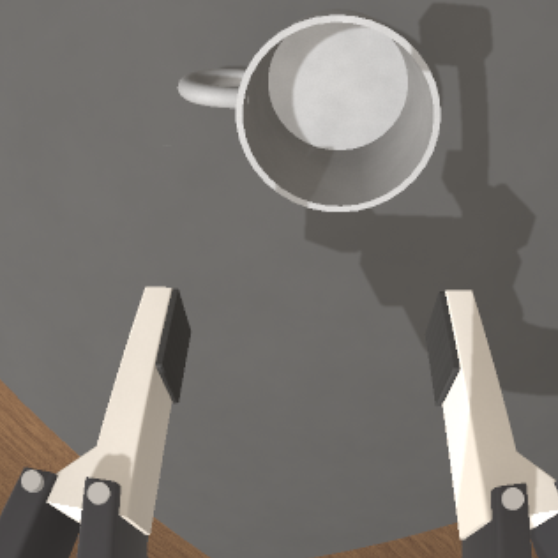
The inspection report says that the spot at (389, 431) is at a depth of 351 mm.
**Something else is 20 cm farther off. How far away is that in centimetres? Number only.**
55.1

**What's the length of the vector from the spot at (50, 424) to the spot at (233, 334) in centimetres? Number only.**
21.5

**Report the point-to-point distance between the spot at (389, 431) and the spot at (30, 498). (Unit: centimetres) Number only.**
31.6

